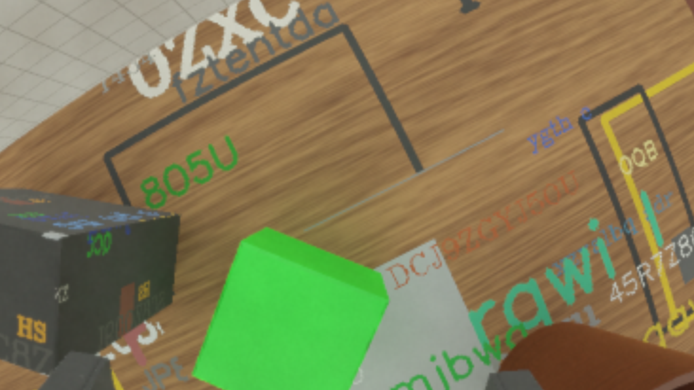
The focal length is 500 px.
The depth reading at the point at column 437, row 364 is 20.7cm.
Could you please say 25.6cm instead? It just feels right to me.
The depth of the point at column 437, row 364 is 20.7cm.
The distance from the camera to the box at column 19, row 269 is 11.1cm.
